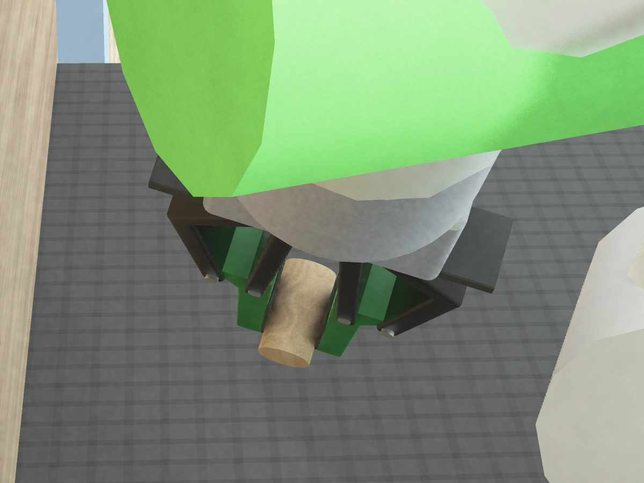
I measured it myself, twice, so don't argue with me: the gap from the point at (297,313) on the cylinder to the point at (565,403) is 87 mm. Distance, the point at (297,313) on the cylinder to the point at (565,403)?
87 mm

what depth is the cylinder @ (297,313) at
595 mm

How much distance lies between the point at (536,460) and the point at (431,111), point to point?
461 mm

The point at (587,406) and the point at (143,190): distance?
423 mm

